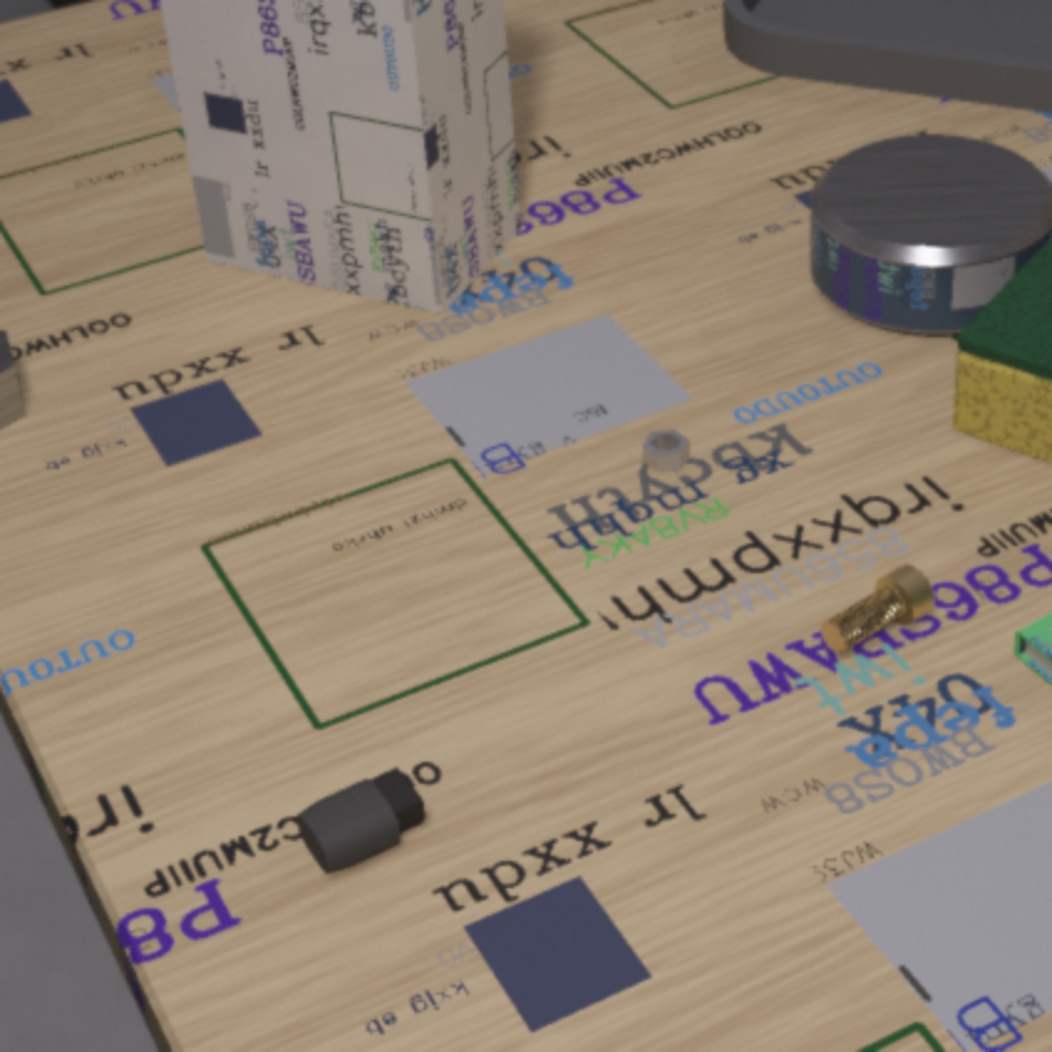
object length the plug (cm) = 3
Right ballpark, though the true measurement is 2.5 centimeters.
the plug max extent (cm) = 2.5
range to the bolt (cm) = 50.5
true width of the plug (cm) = 1.5
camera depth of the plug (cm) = 45.5
